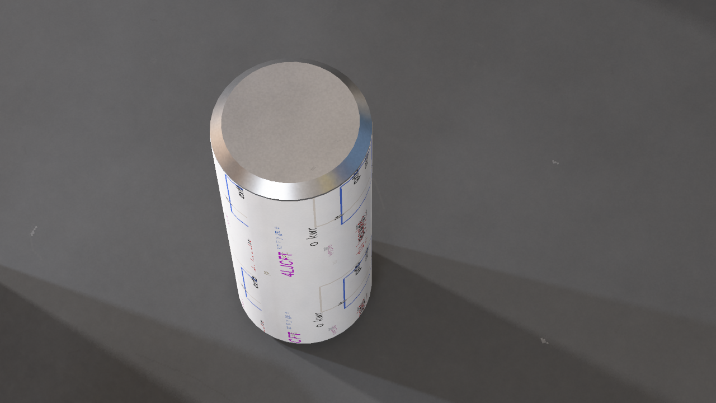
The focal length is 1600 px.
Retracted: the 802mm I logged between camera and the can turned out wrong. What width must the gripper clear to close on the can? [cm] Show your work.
Distance from the camera ≈ 54.5 cm
Endpoints: (221, 200), (371, 200)
Apparent size = 371 − 221 = 150 px
Real size = distance from the camera × apparent size / focal length = 54.5 × 150 / 1600 = 5.1 cm
